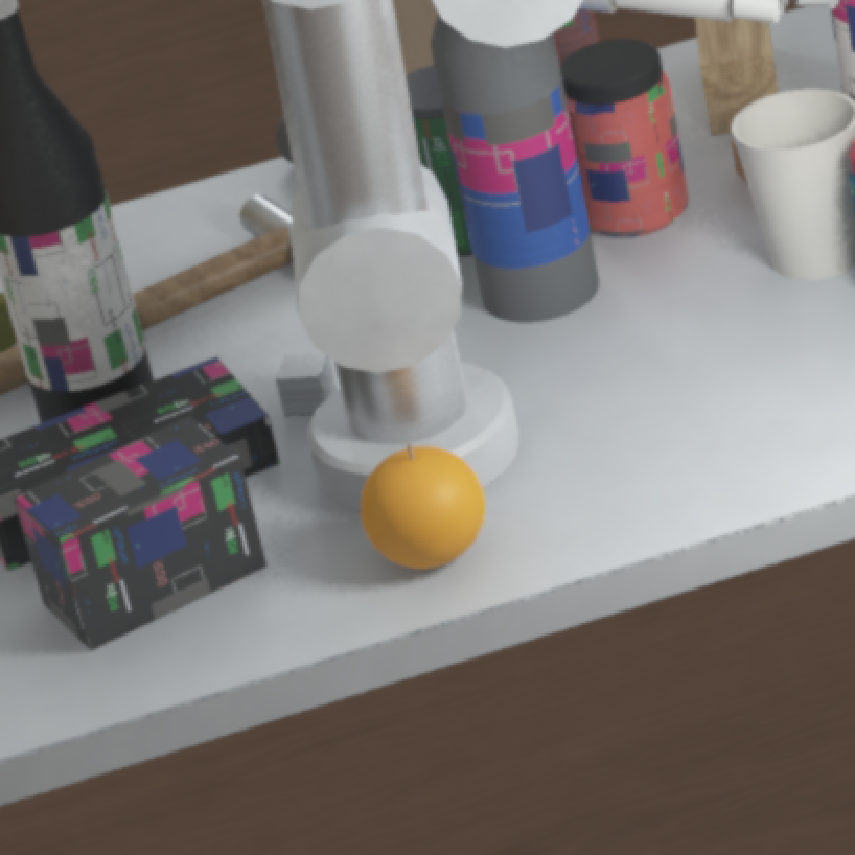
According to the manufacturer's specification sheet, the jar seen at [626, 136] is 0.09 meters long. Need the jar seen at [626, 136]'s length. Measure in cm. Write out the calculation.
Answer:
Actual span = 9.0 cm, as given
So the length is 9.0 cm.
